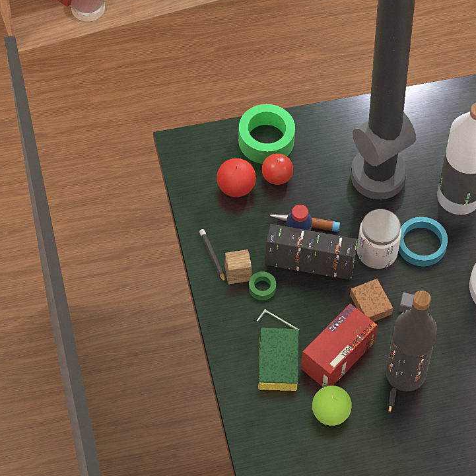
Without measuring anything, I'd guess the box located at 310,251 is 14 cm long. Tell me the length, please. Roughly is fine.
approx. 17 cm
